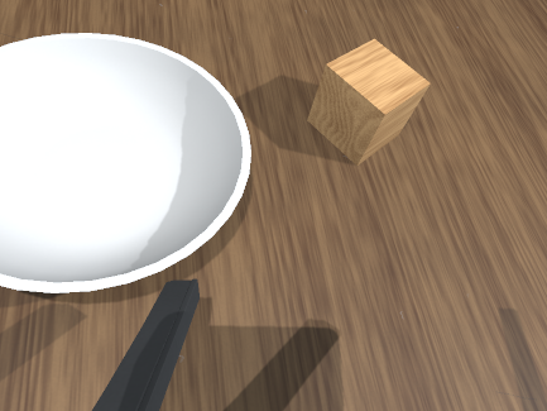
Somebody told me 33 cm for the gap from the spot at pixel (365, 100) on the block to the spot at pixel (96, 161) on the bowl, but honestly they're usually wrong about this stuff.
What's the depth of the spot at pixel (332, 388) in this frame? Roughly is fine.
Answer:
13 cm
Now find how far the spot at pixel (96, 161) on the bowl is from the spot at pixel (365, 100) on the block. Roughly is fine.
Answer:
10 cm
